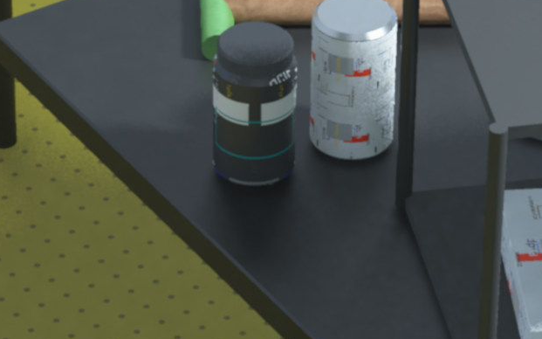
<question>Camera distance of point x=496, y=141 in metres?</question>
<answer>about 2.7 meters</answer>
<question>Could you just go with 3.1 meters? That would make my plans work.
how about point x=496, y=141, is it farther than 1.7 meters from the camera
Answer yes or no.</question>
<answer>yes</answer>
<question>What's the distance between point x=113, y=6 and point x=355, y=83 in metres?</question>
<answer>about 0.3 meters</answer>
